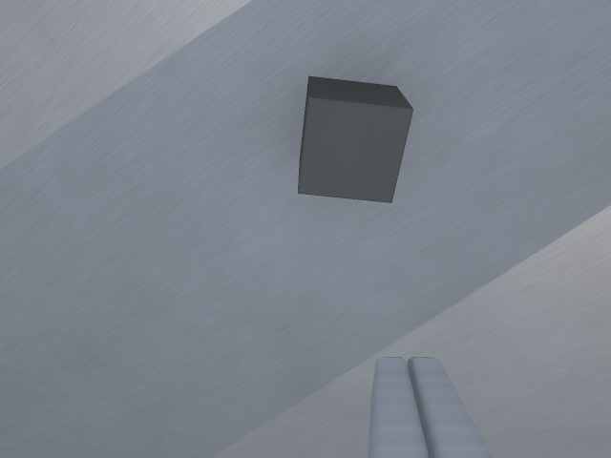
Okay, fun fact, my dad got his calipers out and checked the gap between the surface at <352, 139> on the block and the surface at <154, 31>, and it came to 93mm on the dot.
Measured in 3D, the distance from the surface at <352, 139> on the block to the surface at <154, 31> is 93mm.
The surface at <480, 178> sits 211mm from the camera.
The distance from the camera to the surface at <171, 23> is 179mm.
